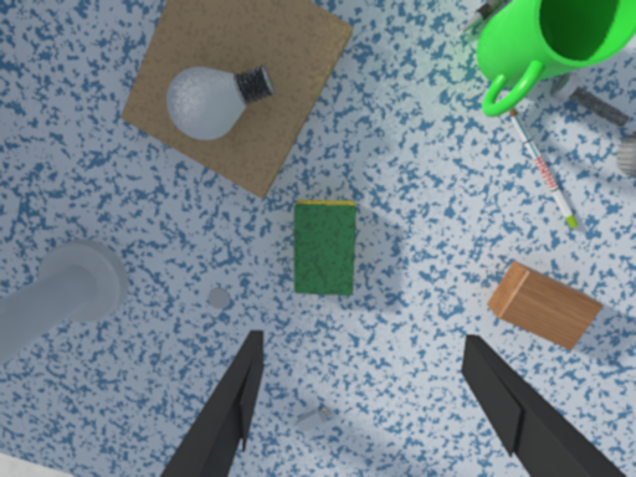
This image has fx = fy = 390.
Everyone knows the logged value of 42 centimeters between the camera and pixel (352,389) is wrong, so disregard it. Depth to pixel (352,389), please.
Around 43.9 centimeters
